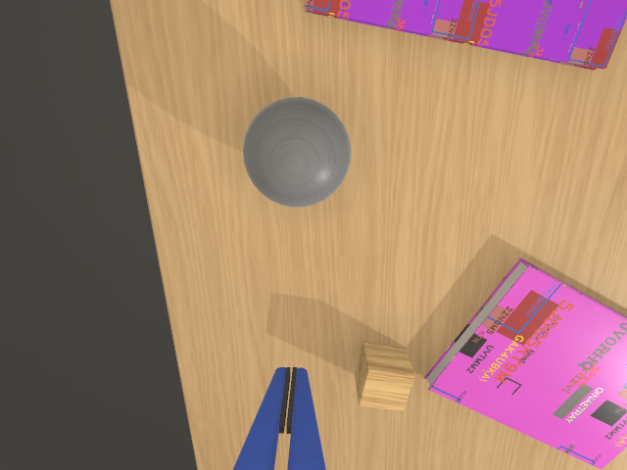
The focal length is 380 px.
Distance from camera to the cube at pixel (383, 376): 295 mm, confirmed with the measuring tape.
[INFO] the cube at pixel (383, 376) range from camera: 295 mm
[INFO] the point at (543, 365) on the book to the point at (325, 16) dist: 314 mm
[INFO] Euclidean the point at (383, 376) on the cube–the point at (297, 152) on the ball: 188 mm
